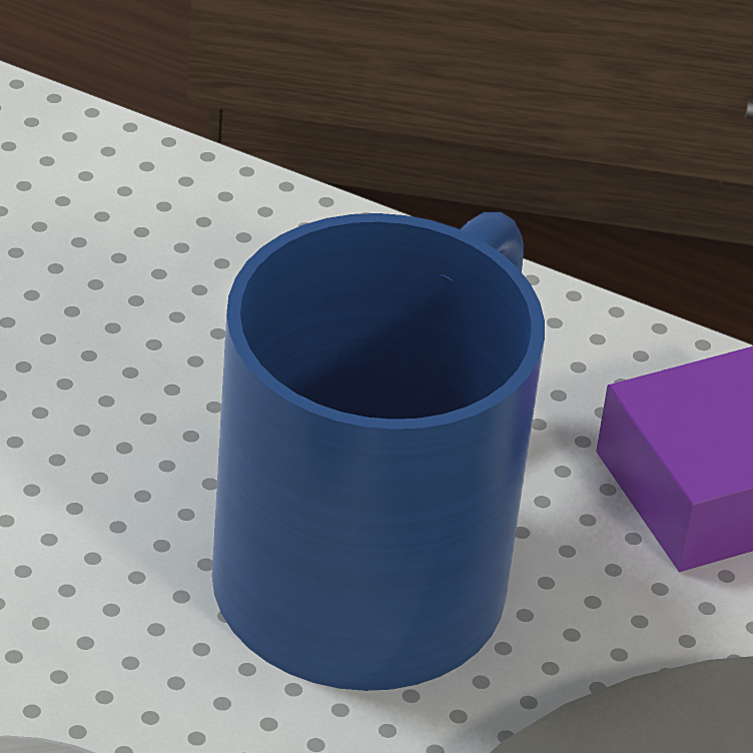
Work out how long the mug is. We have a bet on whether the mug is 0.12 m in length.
0.109 m
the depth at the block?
0.777 m
